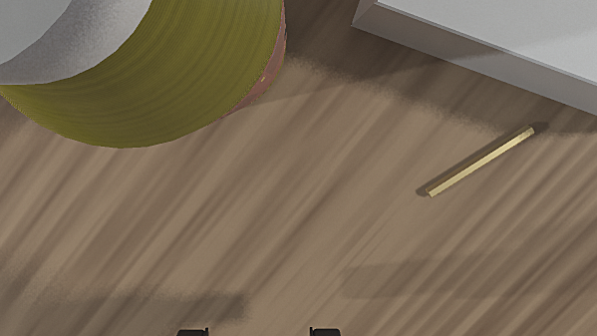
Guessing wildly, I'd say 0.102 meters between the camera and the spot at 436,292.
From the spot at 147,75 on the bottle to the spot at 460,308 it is 0.156 meters.
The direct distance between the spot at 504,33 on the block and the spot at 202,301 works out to 0.135 meters.
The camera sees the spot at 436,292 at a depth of 0.167 meters.
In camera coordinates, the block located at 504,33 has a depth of 0.107 meters.
